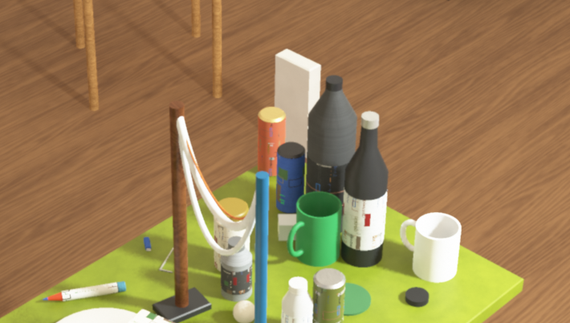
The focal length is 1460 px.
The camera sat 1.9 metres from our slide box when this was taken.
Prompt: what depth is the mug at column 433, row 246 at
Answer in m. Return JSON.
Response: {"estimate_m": 2.56}

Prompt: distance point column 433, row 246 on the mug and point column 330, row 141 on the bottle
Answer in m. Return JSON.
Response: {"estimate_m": 0.26}

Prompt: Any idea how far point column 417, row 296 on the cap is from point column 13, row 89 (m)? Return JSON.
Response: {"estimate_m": 2.28}

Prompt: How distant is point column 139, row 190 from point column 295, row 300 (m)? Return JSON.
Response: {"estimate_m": 1.76}

